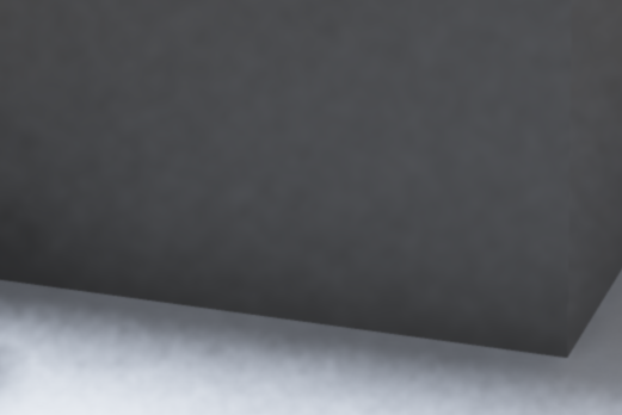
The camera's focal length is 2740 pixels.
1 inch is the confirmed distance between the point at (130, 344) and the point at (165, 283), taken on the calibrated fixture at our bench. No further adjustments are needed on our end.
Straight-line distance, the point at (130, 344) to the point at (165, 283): 1 inch.
